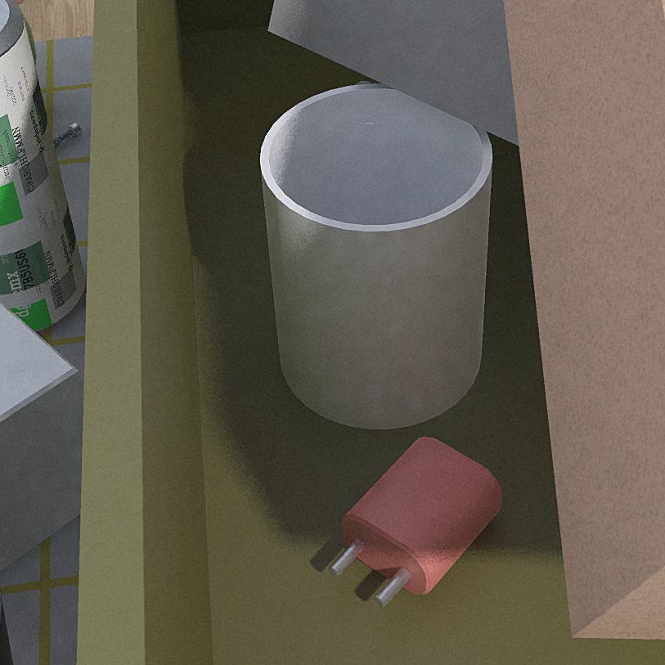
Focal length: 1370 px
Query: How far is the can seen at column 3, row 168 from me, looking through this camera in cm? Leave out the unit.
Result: 48.6
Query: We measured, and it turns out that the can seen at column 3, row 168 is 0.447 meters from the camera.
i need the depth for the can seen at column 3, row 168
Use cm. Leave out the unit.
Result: 44.7
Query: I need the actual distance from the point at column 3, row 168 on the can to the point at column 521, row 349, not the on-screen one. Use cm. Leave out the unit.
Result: 18.9
